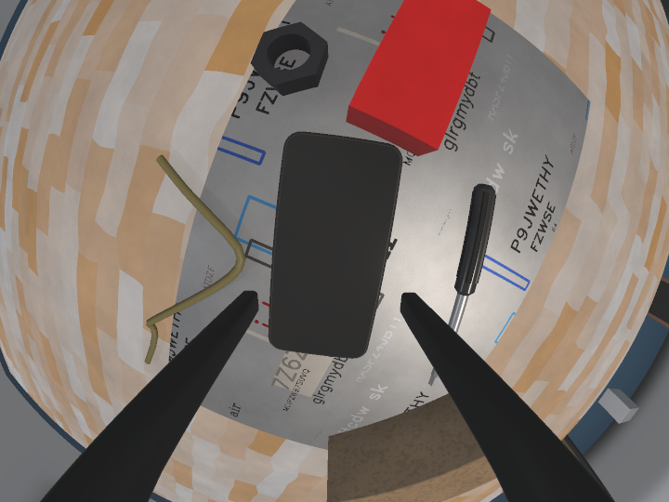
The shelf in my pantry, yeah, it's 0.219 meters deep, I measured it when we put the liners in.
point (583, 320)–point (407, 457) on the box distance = 0.225 meters
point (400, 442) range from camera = 0.17 meters
